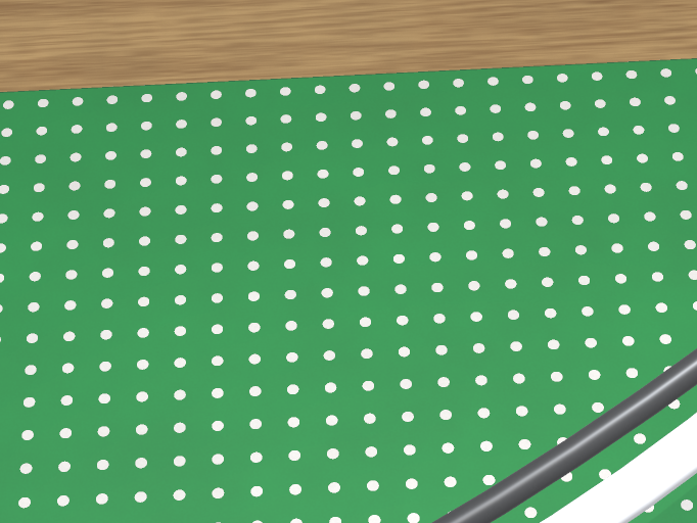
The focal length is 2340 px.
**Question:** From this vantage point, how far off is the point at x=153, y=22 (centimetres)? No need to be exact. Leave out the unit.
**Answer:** 181

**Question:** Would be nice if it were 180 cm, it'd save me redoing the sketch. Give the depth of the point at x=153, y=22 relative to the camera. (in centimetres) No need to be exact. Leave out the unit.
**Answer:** 181

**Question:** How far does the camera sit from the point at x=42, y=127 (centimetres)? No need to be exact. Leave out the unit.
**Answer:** 87

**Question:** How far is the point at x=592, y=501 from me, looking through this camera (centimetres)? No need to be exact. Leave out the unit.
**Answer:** 59

